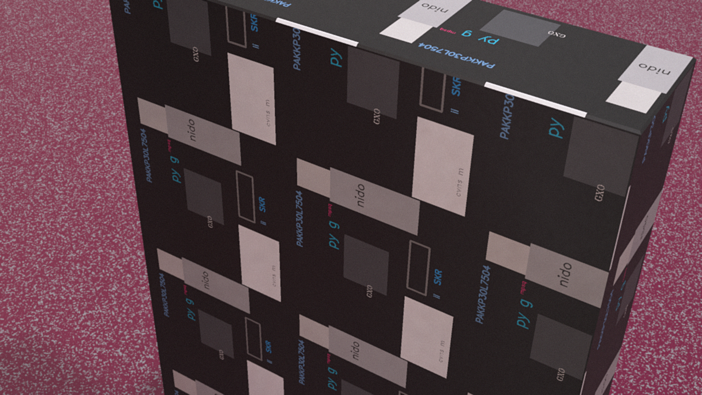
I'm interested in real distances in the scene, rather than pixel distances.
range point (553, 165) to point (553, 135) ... 0.4 inches
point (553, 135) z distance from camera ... 11.2 inches
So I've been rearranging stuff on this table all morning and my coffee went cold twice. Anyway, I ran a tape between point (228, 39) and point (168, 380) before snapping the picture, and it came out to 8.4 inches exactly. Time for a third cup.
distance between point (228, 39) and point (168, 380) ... 8.4 inches
